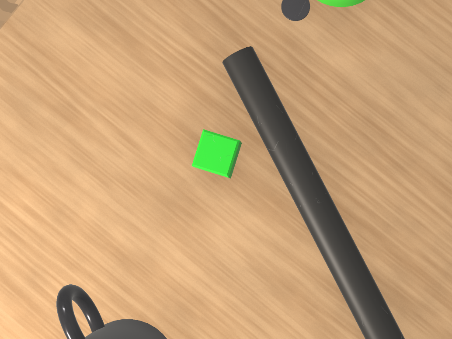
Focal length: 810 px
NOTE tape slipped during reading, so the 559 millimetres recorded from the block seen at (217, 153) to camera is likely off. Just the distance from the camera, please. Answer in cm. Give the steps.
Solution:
Physical size ≈ 2.8 cm
Opposite edges: (197, 147), (236, 159)
Size in the image = sqrt((236 - 197)^2 + (159 - 147)^2) = 41 px
Depth = focal length * physical size / size in the image = 810 * 2.8 / 41 = 55.3 cm
